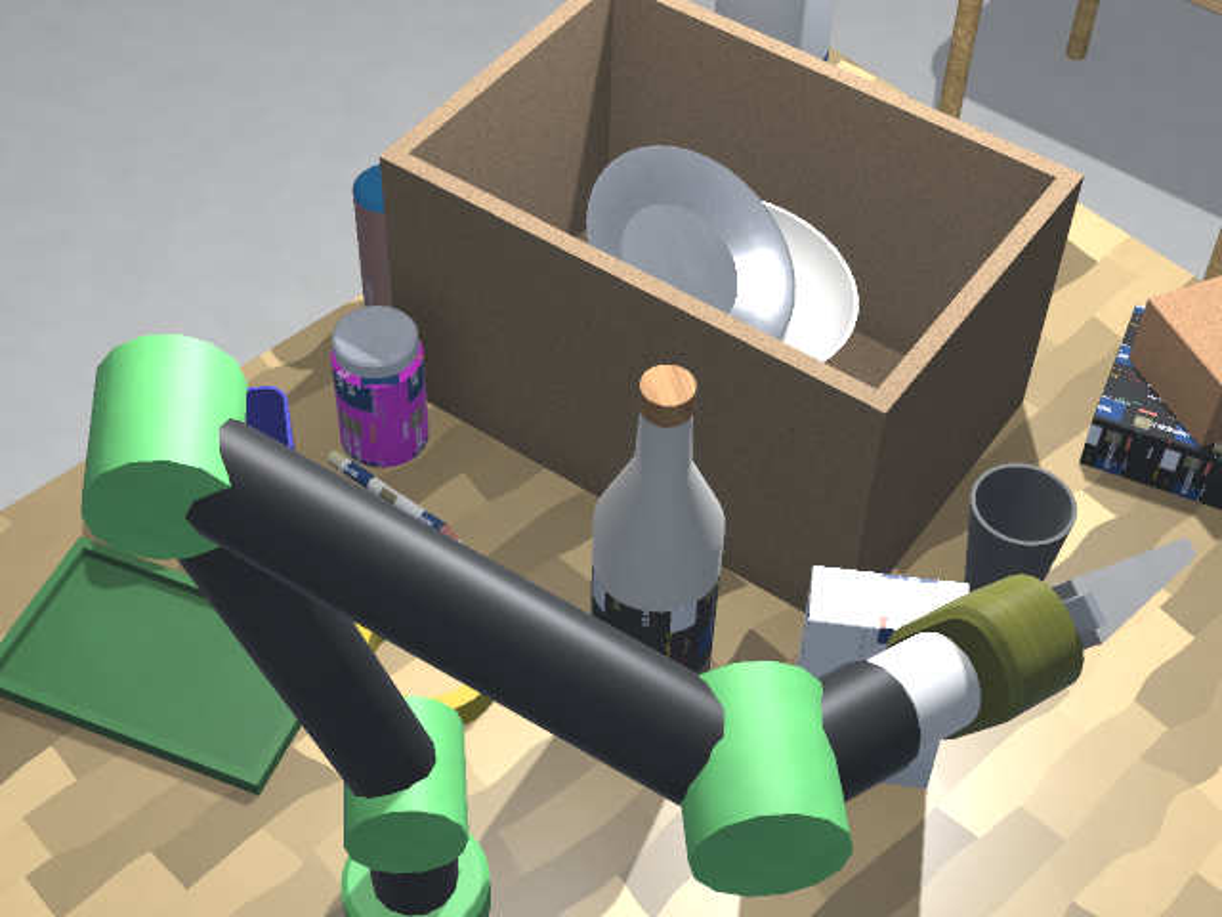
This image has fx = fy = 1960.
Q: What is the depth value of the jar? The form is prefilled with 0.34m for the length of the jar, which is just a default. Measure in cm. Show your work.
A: True size ≈ 11.6 cm
Edges: (372, 306), (386, 466)
Apparent size = sqrt((386 - 372)^2 + (466 - 306)^2) = 161 px
Depth = focal length * true size / apparent size = 1960 * 11.6 / 161 = 141.2 cm
